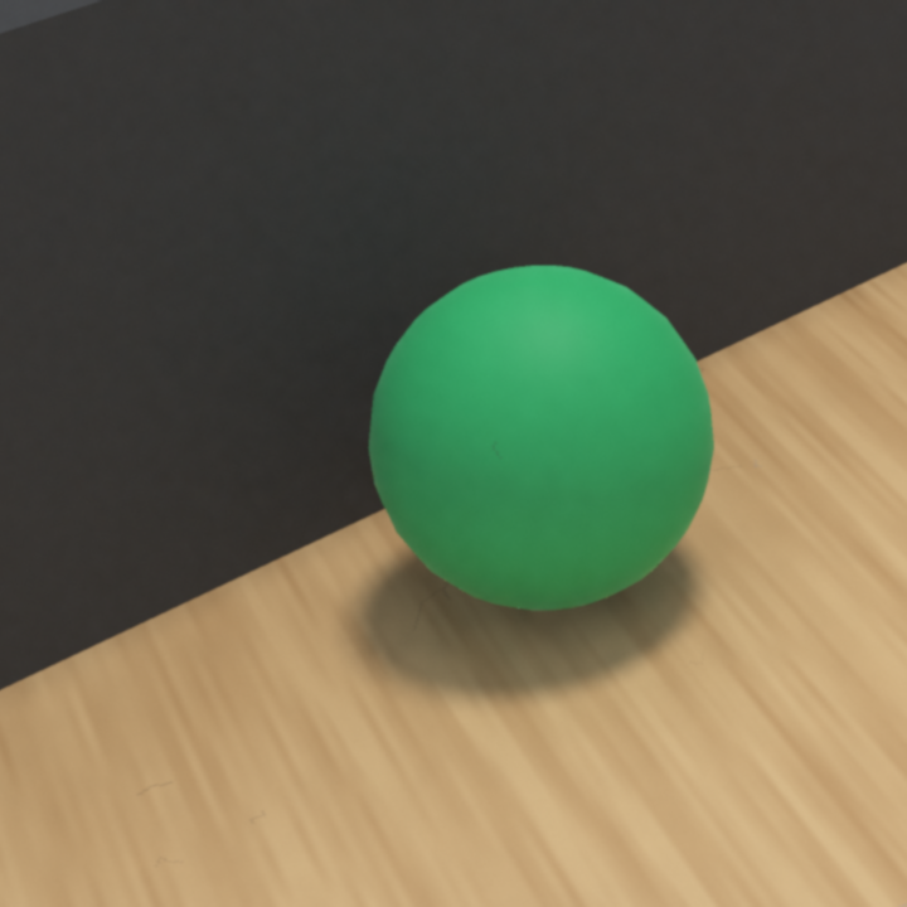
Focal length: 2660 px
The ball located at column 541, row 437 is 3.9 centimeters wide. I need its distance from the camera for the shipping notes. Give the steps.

Physical span: about 3.9 cm (from the question)
Opposite edges: (369, 438), (713, 438)
Apparent span = 713 - 369 = 344 px
Distance = focal length * physical span / apparent span = 2660 * 3.9 / 344 = 30.2 cm
